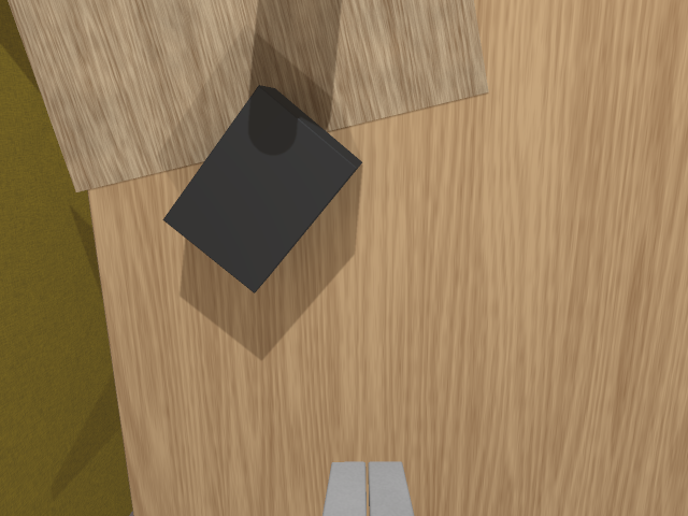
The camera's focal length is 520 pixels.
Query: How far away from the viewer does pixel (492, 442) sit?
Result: The distance between the lens and pixel (492, 442) is 464mm.
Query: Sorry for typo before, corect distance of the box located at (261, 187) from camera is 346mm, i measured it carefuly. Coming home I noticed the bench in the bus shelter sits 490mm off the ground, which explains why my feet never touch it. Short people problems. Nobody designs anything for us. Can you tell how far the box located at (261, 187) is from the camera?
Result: Measured from the camera, the box located at (261, 187) is 346mm away.
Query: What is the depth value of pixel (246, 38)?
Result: Pixel (246, 38) is at a depth of 364mm.
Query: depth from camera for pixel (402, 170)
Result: Measured from the camera, pixel (402, 170) is 376mm away.
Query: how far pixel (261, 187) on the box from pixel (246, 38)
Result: Going straight from pixel (261, 187) on the box to pixel (246, 38) covers 109mm.
